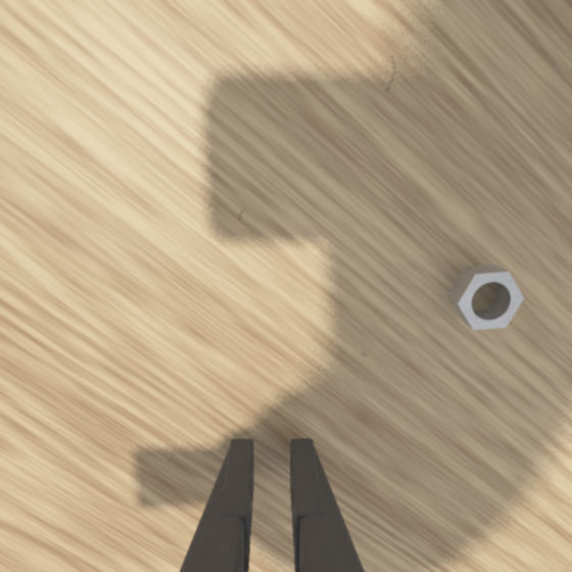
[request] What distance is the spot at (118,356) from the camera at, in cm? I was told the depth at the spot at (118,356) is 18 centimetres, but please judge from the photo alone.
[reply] In camera coordinates, the spot at (118,356) has a depth of 15.4 centimeters.
